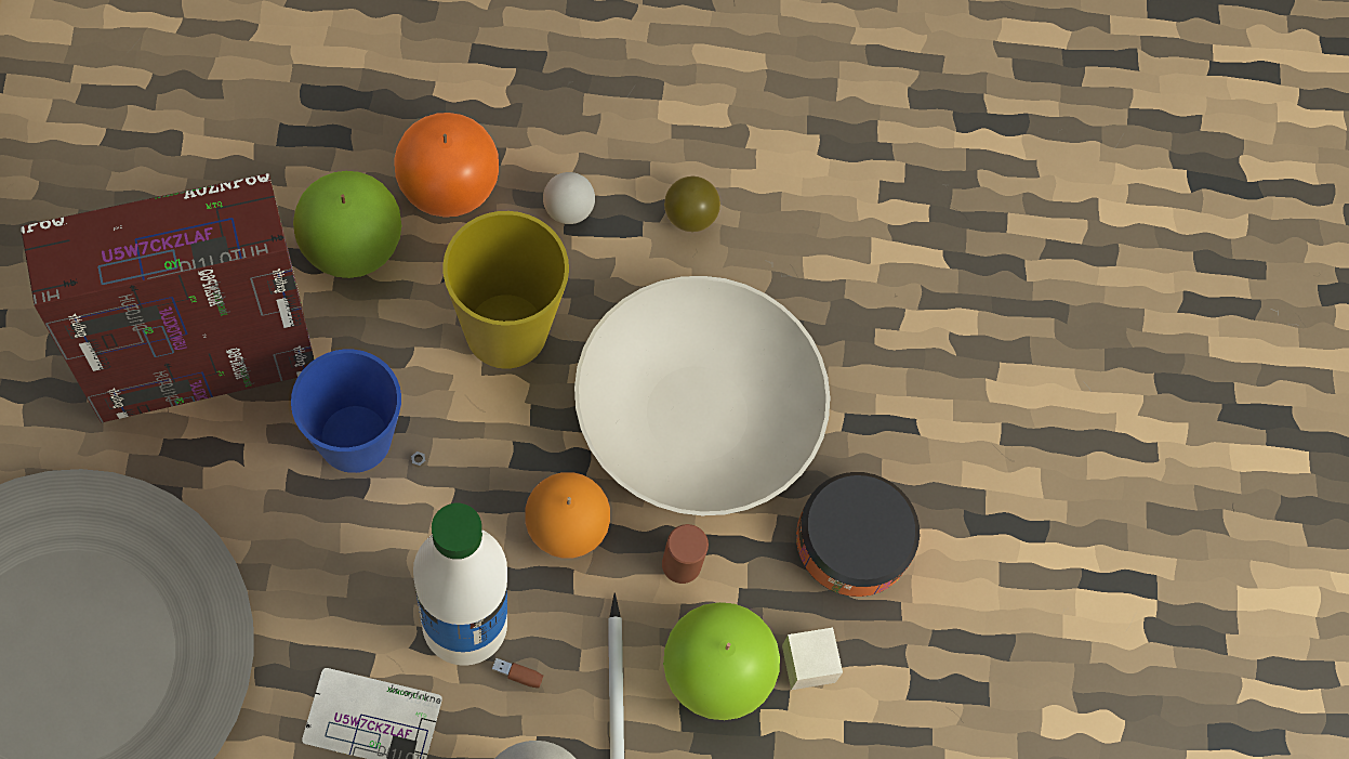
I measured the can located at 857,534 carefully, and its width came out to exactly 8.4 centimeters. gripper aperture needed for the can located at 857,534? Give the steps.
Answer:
Actual size = 8.4 cm (your figure)
No estimate is needed, so the answer is 8.4 cm.
